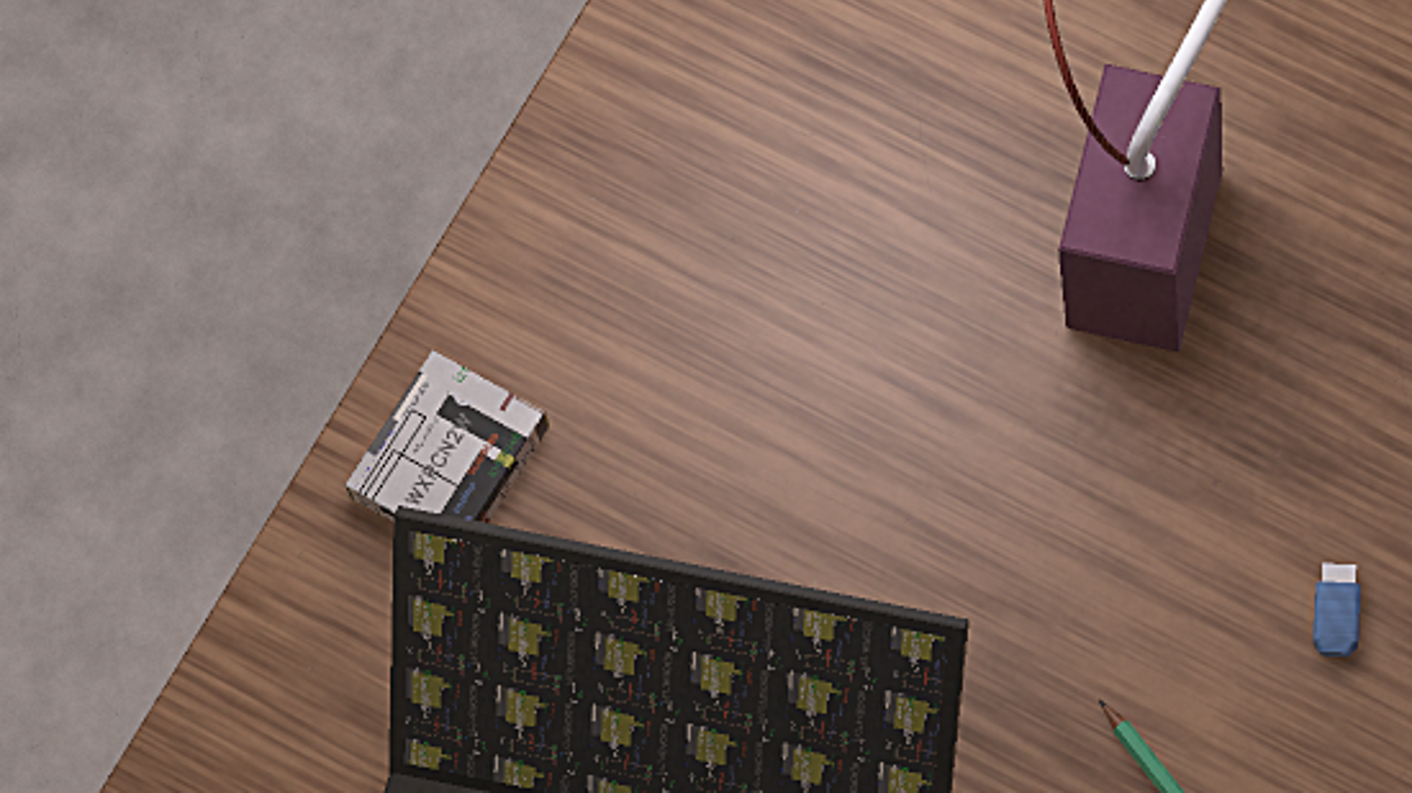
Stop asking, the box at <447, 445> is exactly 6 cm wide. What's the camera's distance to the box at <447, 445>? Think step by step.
Physical span ~ 6.0 cm (from the question)
Edge pixels: (390, 418), (505, 491)
Span in pixels = sqrt((505 - 390)**2 + (491 - 418)**2) = 136 px
Focal length ~ 5530 px
Depth = focal length * physical span / span in pixels = 5530 * 6.0 / 136 = 244.0 cm
